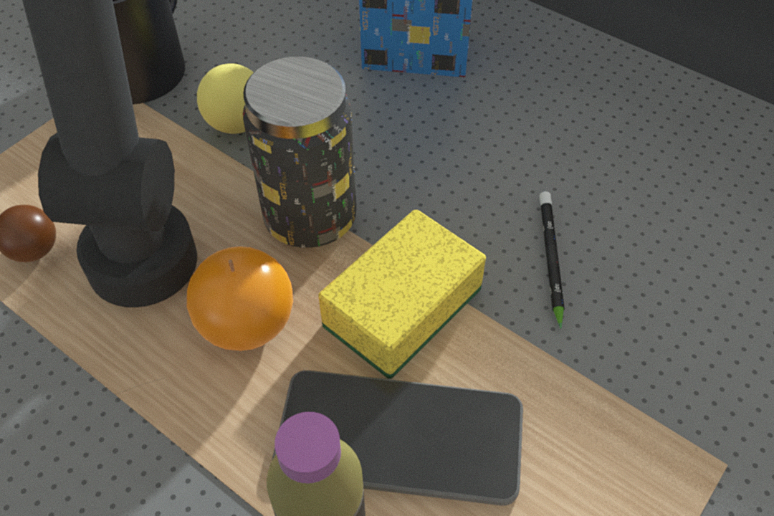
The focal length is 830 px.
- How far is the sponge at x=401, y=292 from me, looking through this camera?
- It's 22 in away.
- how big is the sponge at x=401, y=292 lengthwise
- Looks like 4.3 in.
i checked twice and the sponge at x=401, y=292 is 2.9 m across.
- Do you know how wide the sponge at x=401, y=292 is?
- Roughly 2.9 in. The 2.9 m figure must have the wrong number or unit.
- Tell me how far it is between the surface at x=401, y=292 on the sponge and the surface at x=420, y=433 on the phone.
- 3.7 in
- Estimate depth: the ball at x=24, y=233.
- About 23.3 in from the camera.
